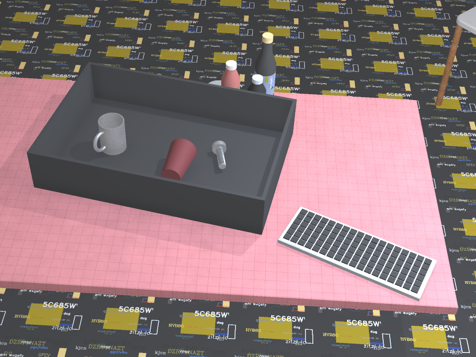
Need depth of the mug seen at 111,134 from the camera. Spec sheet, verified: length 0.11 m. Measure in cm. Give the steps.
Real size = 11.0 cm (as stated)
Edges: (109, 112), (109, 154)
Apparent size = 154 - 112 = 42 px
Focal length ≈ 760 px
Depth = focal length × real size / apparent size = 760 × 11.0 / 42 = 199.0 cm
